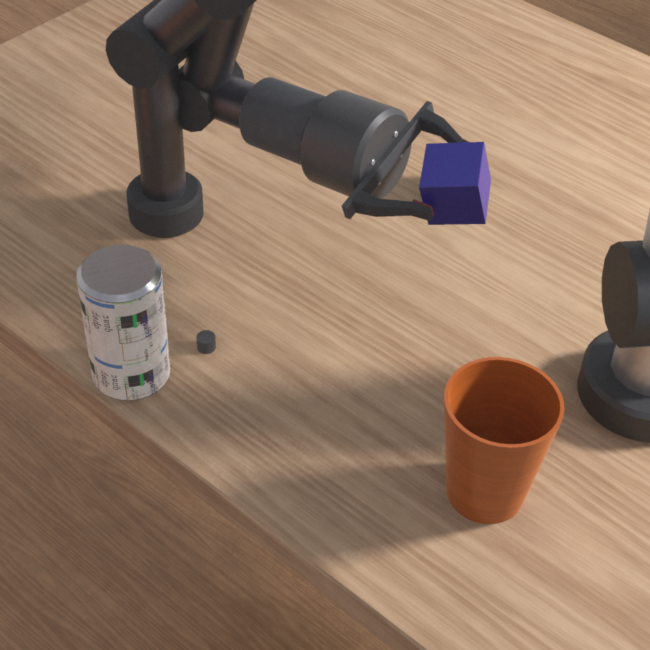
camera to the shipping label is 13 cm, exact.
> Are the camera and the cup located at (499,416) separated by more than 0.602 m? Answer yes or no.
yes
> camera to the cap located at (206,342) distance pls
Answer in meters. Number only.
1.031
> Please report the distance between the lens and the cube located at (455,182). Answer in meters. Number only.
0.929
